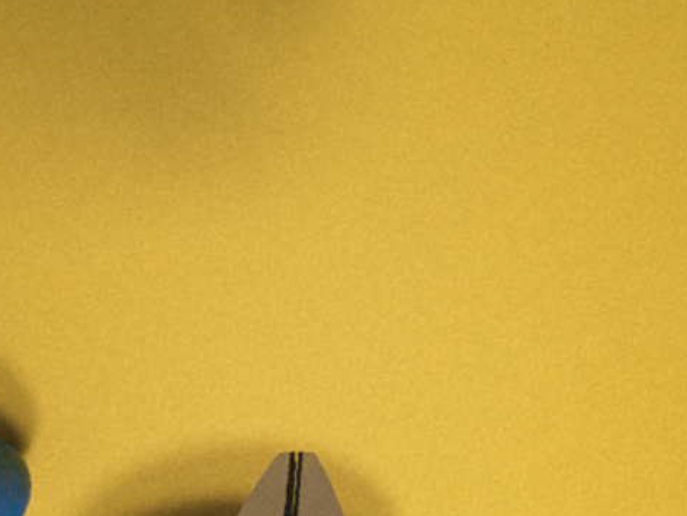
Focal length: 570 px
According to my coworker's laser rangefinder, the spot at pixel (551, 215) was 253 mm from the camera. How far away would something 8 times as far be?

2024 mm.

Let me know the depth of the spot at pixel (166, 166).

Around 217 mm.

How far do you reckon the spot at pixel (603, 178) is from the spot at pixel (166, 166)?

Around 186 mm.

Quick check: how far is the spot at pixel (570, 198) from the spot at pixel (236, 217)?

Around 146 mm.

